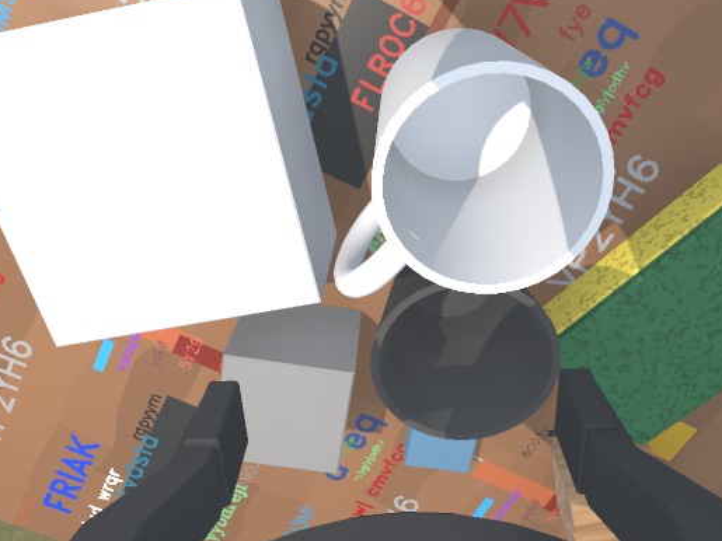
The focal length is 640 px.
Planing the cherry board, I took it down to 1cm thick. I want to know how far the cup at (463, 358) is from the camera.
28.2cm
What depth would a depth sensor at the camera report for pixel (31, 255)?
23.2cm
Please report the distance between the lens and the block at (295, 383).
26.8cm
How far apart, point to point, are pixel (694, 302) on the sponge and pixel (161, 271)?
21.5cm
